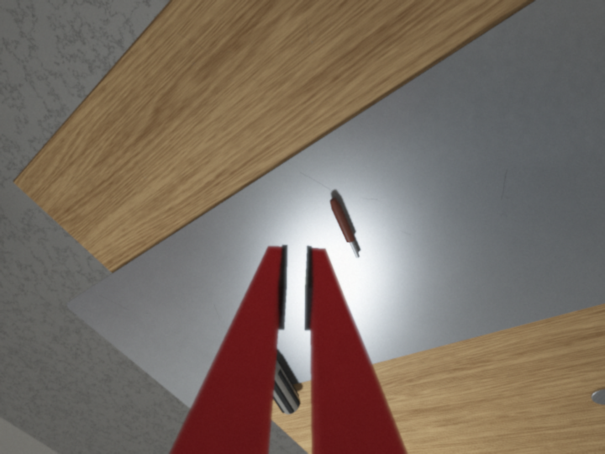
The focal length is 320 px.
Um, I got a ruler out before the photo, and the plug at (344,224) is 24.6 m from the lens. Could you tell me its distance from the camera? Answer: I think there's been a mix-up: it looks like 24.6cm, not 24.6 m.
